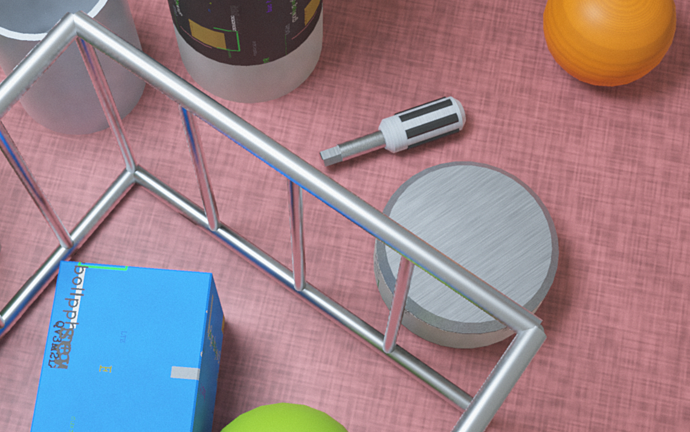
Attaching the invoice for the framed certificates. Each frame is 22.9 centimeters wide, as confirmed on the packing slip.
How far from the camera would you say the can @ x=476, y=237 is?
about 52.1 centimeters
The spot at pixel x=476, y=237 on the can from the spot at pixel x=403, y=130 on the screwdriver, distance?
about 7.2 centimeters
